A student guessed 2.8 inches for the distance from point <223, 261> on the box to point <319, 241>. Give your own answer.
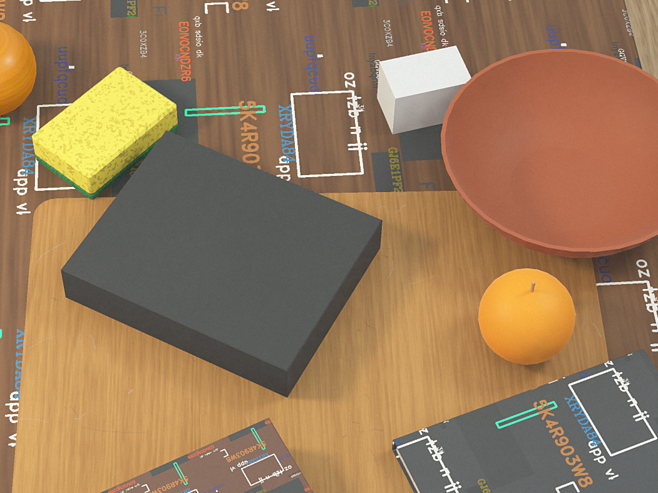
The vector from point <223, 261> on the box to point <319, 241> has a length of 2.7 inches.
